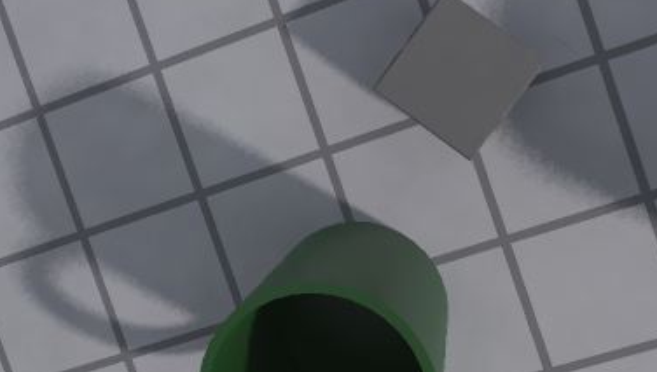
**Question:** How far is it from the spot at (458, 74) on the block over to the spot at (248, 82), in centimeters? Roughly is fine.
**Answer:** 9cm

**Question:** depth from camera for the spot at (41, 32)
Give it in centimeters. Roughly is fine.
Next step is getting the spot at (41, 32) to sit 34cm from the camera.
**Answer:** 35cm

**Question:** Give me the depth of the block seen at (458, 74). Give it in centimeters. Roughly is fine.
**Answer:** 29cm

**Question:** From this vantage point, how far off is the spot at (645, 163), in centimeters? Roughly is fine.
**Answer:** 33cm

